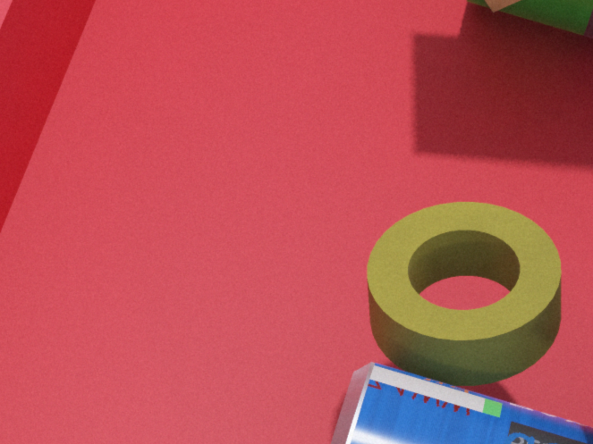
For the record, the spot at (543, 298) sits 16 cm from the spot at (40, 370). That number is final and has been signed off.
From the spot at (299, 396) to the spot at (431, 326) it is 7.7 cm.
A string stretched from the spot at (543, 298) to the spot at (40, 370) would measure 16 cm.
